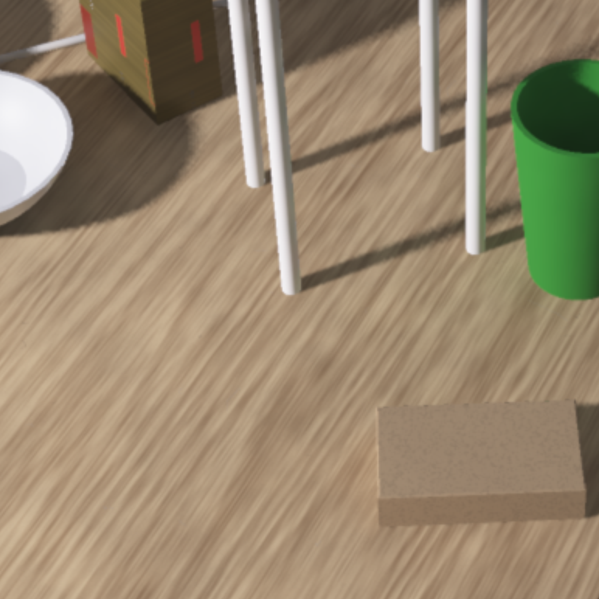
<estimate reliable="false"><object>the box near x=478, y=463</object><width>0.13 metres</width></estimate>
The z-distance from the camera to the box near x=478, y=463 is 0.925 metres.
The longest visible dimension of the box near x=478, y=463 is 0.094 metres.
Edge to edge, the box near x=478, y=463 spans 0.057 metres.
